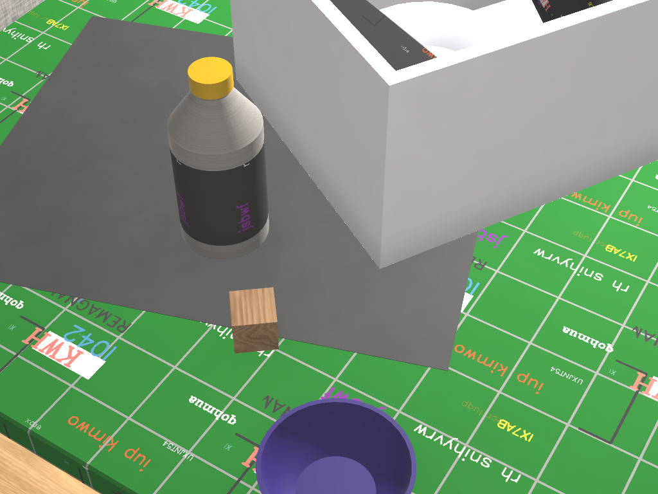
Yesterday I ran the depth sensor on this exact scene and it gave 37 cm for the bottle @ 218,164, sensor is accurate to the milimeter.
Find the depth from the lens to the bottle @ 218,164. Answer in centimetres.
Using the given value, 37 cm.
